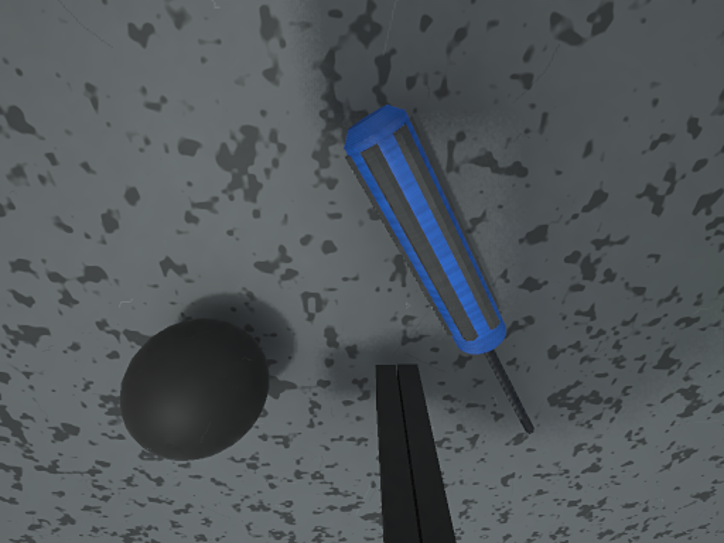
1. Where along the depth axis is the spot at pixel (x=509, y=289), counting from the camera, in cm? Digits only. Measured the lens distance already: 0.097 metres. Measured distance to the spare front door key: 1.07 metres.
9.7
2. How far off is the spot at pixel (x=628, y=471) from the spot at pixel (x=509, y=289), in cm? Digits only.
11.3
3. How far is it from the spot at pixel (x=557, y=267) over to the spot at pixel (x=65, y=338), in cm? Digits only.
14.4
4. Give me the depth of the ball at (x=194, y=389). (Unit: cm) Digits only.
7.1
